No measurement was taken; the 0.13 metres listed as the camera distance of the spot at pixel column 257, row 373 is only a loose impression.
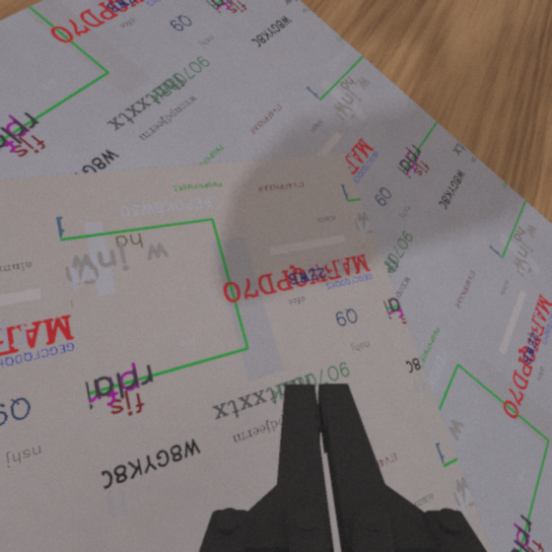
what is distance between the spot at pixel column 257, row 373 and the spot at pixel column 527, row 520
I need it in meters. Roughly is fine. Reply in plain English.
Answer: Roughly 0.16 metres in a straight line.
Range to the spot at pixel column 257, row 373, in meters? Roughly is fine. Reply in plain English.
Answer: Around 0.16 metres.
